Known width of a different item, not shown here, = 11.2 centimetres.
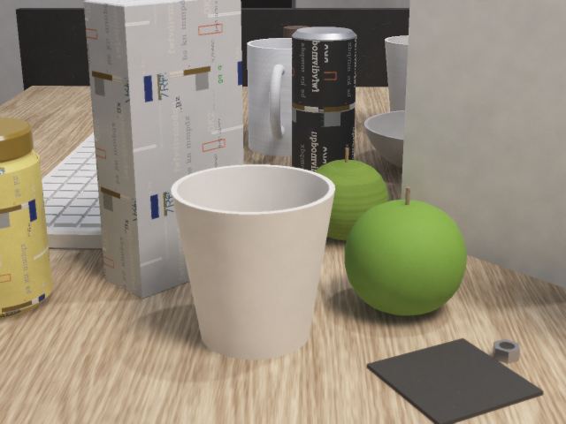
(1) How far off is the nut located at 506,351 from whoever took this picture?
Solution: Approximately 45 centimetres.
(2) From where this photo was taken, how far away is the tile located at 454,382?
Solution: Somewhere near 42.9 centimetres.
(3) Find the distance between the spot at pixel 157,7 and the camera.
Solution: Roughly 48.5 centimetres from the viewpoint.
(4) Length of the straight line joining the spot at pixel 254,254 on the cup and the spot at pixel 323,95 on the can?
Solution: Roughly 29.2 centimetres in a straight line.
